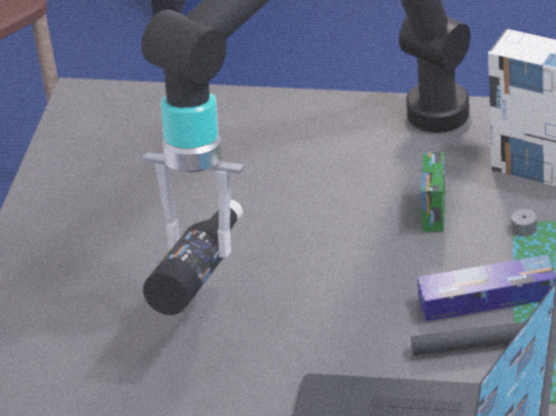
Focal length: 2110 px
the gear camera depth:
9.4 feet
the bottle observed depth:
8.6 feet
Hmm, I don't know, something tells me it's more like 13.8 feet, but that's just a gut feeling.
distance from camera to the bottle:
8.6 feet
